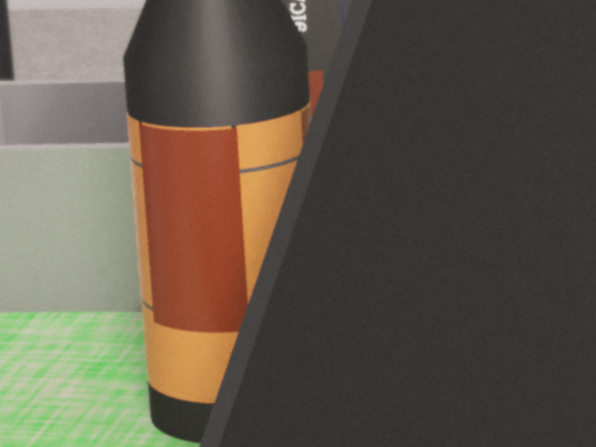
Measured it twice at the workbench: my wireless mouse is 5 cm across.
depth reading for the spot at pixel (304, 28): 101.3 cm
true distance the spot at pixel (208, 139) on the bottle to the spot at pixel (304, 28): 29.8 cm
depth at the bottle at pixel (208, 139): 72.3 cm
